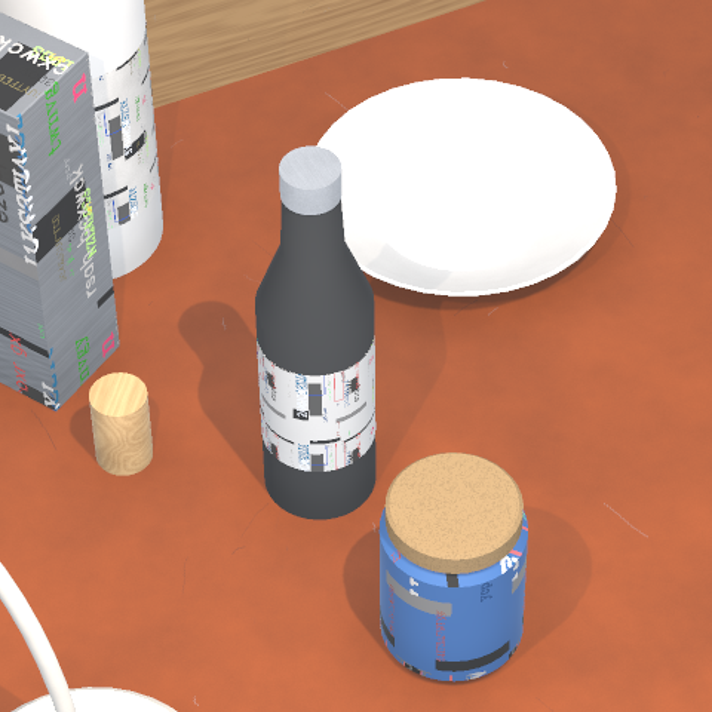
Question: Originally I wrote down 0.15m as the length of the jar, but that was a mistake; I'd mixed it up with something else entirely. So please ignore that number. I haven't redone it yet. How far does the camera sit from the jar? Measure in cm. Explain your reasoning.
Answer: Physical size ≈ 11.7 cm
Endpoints: (453, 453), (453, 680)
Apparent size = 680 − 453 = 227 px
Focal length ≈ 2900 px
Distance = focal length × physical size / apparent size = 2900 × 11.7 / 227 = 149.5 cm
